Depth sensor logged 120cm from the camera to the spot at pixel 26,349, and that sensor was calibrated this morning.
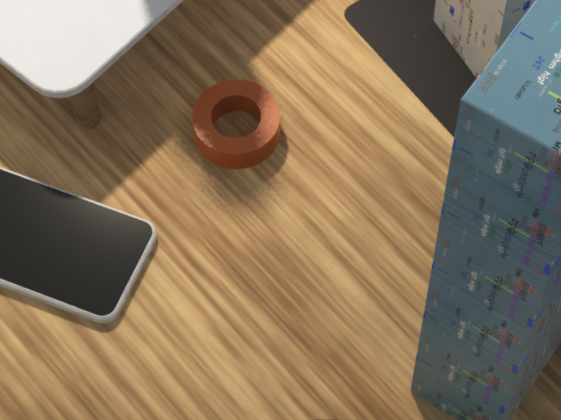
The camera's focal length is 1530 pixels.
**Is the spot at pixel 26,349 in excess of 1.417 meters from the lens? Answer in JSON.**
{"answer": false}

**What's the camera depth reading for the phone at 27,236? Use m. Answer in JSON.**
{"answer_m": 1.235}

